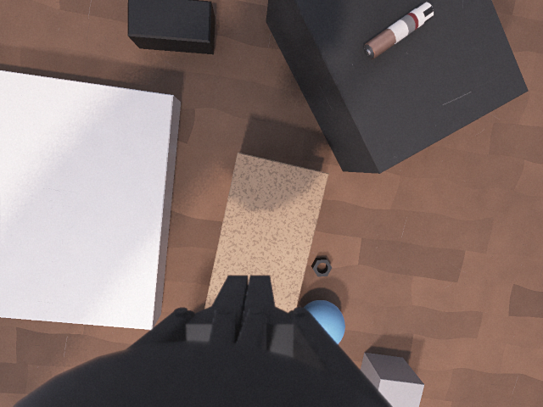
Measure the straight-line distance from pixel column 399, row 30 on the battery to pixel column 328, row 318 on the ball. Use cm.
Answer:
22 centimetres.
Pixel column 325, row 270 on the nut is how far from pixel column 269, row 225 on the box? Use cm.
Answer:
8.5 centimetres.
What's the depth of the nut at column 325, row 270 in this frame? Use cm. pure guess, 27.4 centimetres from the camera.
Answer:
30.1 centimetres.
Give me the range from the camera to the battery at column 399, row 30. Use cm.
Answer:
19 centimetres.
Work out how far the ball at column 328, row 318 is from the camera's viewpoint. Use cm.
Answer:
27.2 centimetres.
